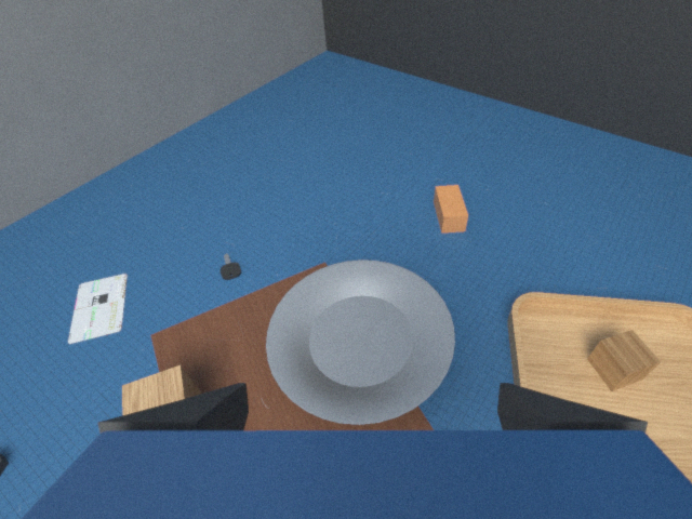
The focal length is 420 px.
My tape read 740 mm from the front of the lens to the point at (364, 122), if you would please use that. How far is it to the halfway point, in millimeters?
370 mm.
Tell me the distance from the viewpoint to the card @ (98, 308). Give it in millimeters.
504 mm.
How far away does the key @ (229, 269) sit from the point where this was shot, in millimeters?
526 mm.
